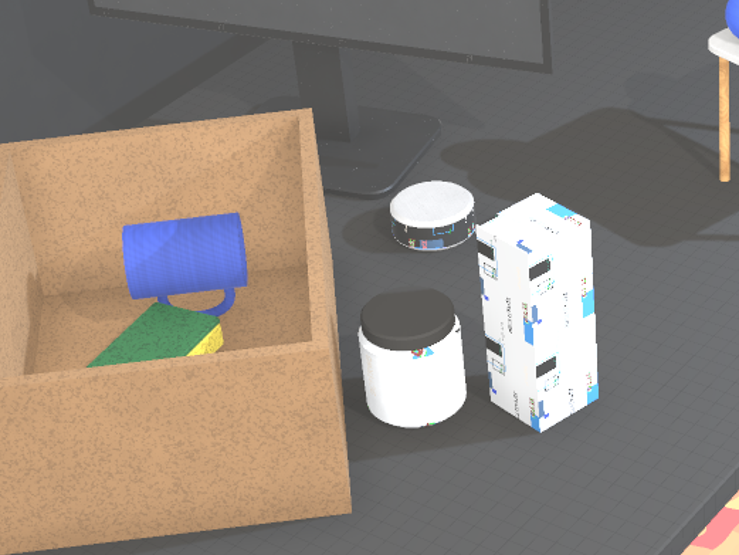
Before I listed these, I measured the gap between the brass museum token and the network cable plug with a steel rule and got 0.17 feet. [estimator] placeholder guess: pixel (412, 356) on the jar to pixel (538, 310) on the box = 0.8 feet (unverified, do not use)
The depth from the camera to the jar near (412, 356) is 5.8 feet.
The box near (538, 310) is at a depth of 5.7 feet.
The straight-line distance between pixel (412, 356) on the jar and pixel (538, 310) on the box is 0.4 feet.
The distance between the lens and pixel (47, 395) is 5.4 feet.
